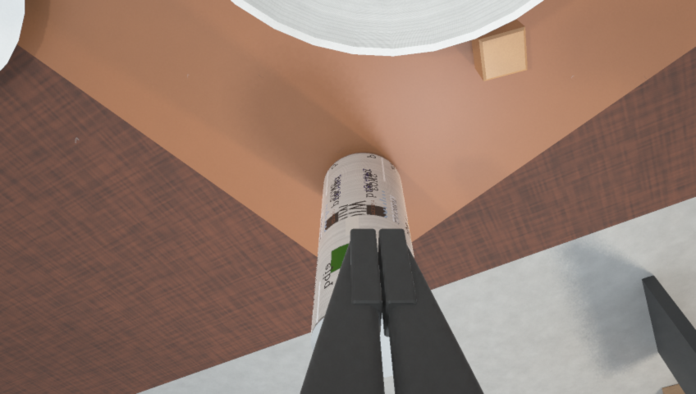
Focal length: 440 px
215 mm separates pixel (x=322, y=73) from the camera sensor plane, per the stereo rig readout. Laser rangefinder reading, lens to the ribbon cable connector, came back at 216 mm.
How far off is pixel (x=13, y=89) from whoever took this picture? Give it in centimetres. 22 cm
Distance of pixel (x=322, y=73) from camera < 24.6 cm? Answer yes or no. Yes
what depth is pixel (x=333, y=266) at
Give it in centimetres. 17.4 cm
